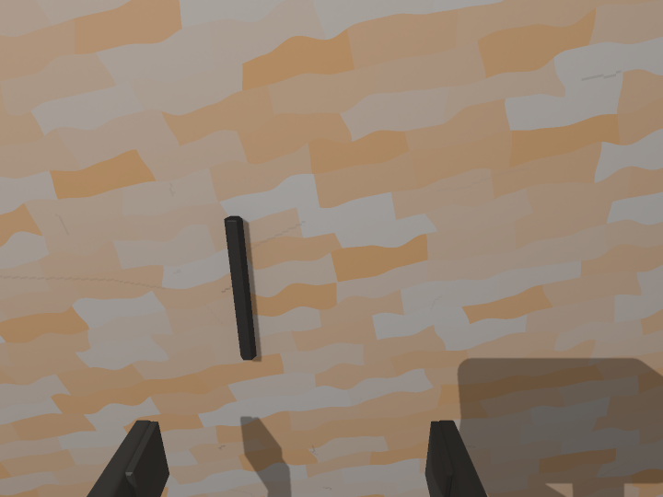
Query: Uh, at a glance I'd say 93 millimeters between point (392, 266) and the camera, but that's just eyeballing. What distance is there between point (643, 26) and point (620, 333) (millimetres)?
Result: 92
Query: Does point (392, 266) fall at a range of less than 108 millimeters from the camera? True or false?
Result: False
